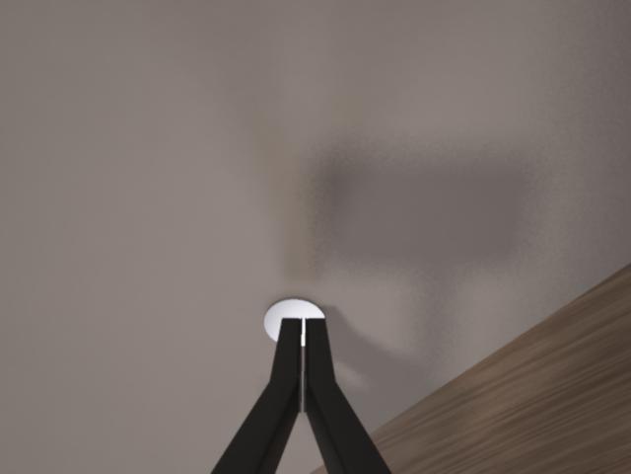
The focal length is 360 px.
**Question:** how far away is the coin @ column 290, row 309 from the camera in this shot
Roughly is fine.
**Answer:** 14 centimeters

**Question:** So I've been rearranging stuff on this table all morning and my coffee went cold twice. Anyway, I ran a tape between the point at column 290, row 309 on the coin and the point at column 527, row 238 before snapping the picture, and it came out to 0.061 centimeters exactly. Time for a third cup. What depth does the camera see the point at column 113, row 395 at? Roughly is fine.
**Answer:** 17 centimeters

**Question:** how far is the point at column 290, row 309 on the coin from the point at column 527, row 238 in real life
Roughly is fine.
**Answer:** I think there's been a mix-up: it looks like 9 centimeters, not 0.061 centimeters.

